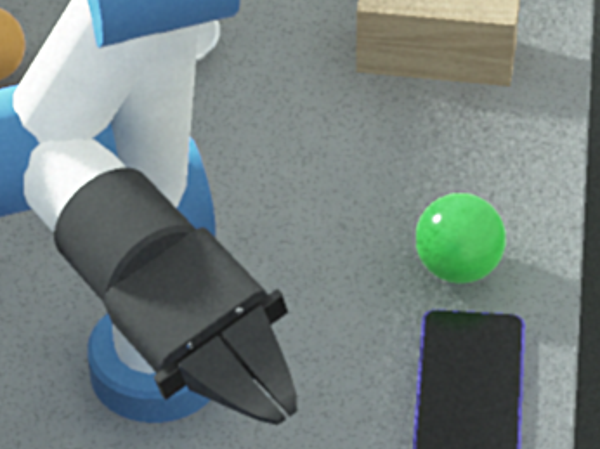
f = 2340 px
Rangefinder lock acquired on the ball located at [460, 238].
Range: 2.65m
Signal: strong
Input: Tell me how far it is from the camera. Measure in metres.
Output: 2.65
